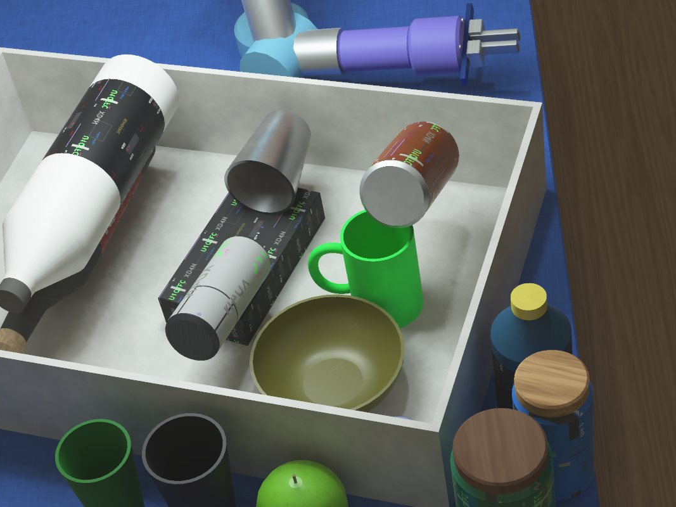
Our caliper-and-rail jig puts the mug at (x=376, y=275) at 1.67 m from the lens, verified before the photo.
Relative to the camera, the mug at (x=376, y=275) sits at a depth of 1.67 m.
